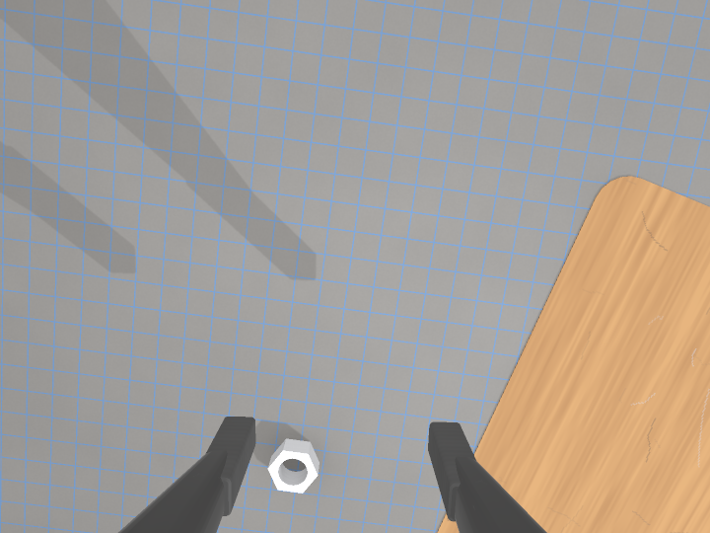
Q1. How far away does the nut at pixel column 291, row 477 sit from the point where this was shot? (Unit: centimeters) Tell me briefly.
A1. About 18 cm.

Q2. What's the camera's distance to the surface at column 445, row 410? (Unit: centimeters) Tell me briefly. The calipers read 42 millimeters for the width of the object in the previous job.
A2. 18 cm.

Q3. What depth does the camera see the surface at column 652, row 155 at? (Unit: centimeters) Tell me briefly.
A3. Estimated at 16.4 cm.

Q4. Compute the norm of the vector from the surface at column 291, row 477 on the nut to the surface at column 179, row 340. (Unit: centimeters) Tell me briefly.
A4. 6.6 cm

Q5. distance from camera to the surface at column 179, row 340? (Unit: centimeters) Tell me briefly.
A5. The depth is 17.5 cm.

